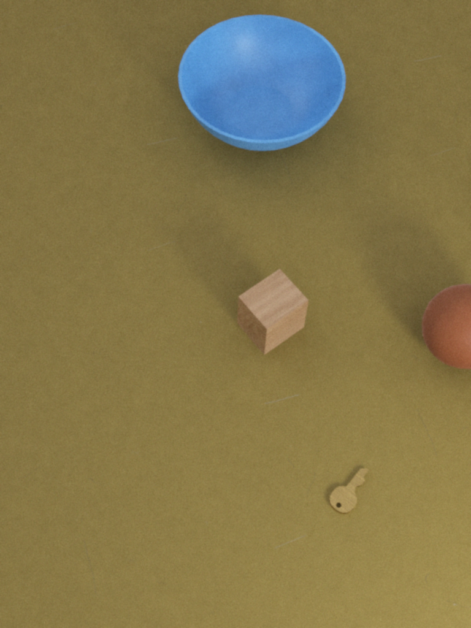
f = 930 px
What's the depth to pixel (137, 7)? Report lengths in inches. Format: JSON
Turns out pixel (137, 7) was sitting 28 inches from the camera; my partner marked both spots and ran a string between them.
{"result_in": 28}
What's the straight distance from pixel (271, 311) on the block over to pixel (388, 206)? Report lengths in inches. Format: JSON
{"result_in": 5.3}
